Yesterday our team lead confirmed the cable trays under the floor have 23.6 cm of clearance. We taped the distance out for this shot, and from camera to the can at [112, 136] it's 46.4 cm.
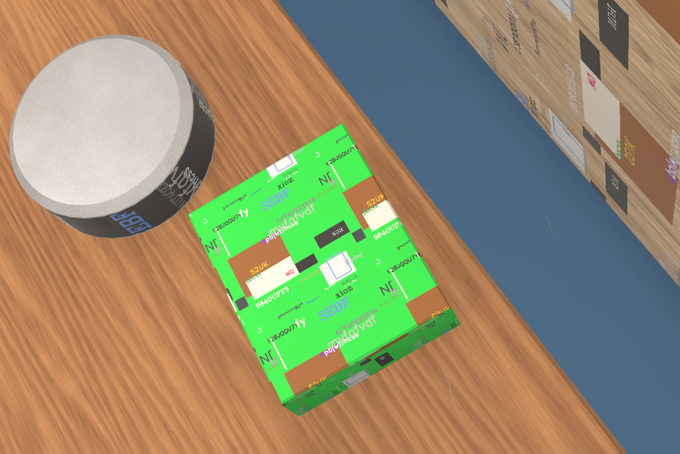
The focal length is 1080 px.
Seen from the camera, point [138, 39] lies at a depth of 48 cm.
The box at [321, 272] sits 42.9 cm from the camera.
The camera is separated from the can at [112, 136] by 46.4 cm.
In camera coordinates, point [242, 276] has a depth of 43.6 cm.
